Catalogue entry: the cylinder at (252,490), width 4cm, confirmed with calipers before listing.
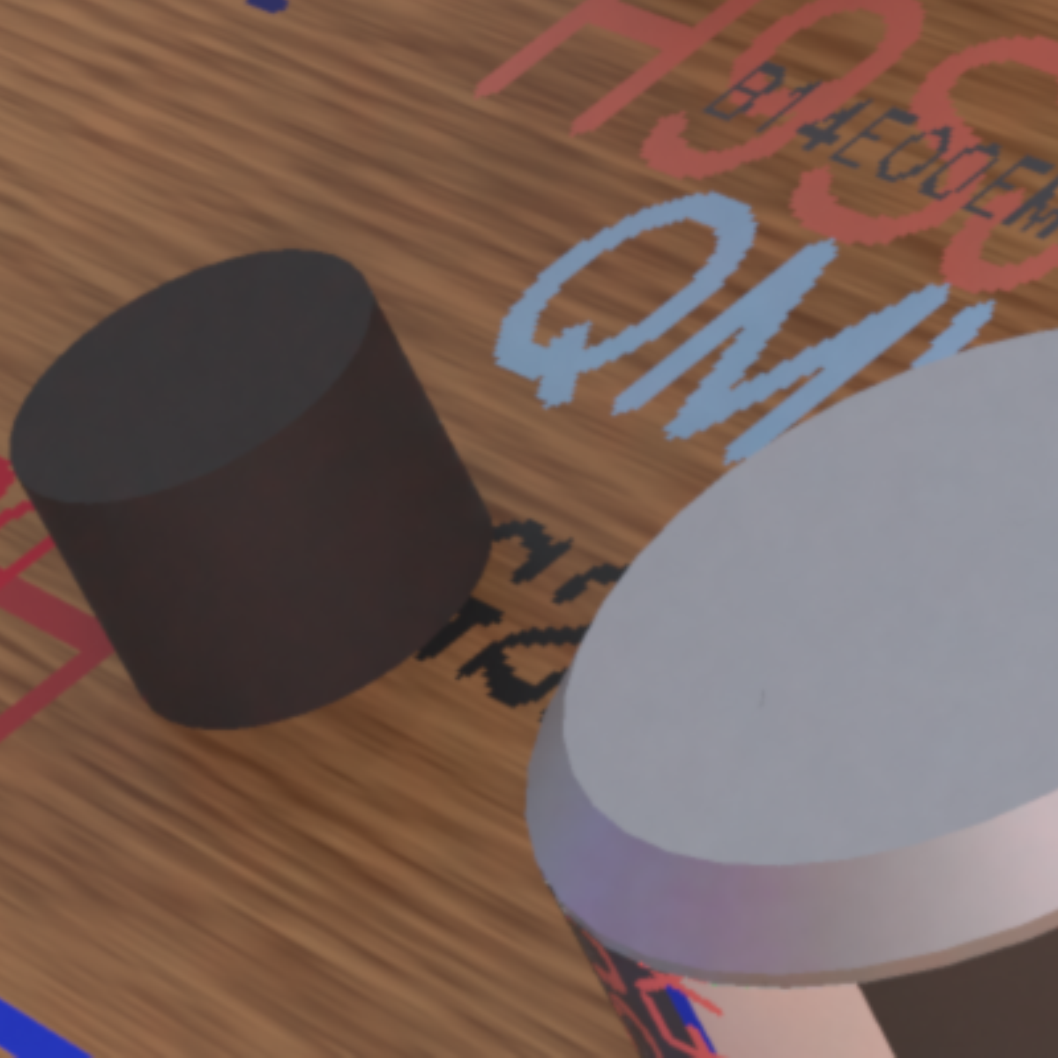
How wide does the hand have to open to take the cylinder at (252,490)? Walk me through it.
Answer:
Physical size = 4.0 cm, as given
Answer: 4.0 cm
